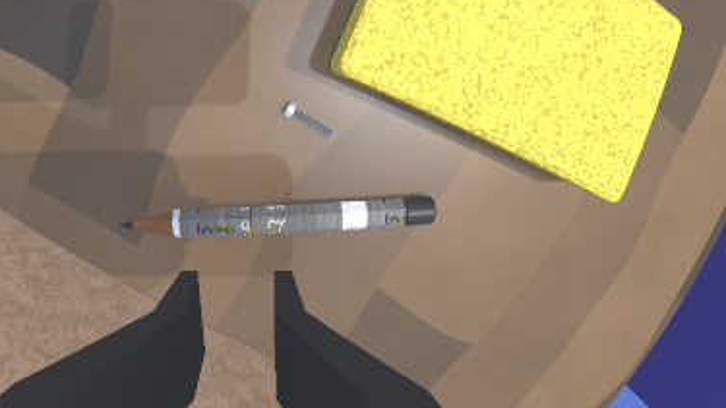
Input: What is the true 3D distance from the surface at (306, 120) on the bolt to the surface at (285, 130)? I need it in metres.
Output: 0.009 meters.
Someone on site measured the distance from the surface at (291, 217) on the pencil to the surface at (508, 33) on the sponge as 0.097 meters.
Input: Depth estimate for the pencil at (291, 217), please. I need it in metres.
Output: 0.179 meters.
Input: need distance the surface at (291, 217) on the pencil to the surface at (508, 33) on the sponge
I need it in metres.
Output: 0.097 meters.
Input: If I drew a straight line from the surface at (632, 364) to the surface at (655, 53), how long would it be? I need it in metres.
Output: 0.172 meters.
